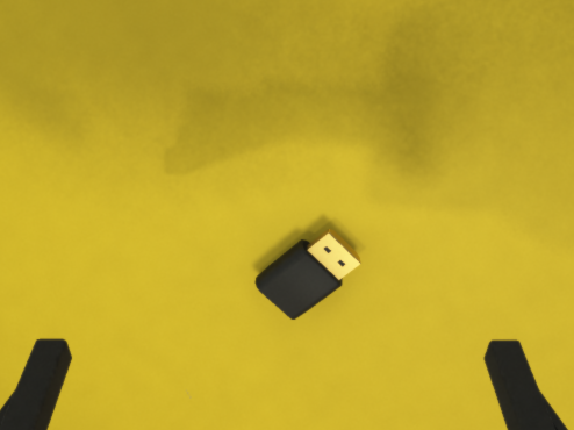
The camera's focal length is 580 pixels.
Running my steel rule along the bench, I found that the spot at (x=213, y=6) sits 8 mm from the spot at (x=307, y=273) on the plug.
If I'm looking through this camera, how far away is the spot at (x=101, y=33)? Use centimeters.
15.3 cm
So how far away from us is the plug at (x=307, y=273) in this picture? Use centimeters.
17.3 cm
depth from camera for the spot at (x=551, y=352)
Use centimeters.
18.9 cm
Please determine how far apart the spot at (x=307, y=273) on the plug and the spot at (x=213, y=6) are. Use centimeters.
That 8 mm doesn't fit this picture. I'd estimate 8 cm.
